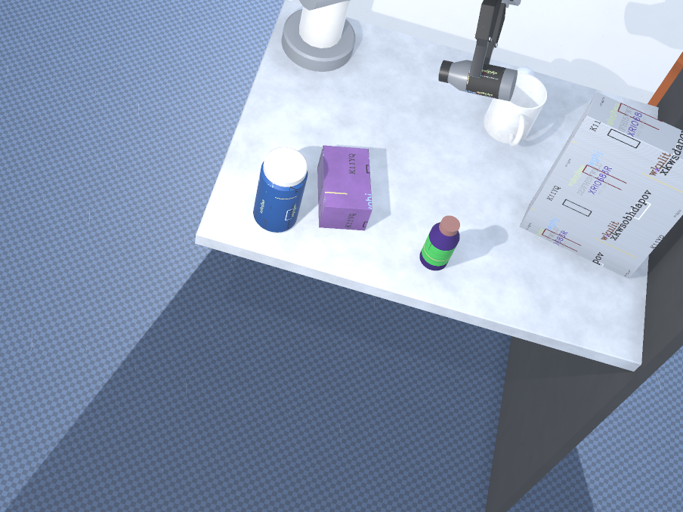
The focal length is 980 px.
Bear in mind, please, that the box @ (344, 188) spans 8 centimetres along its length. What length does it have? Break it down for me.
Actual size ≈ 8.0 cm, as given
There's nothing to calculate: the length is 8.0 cm.
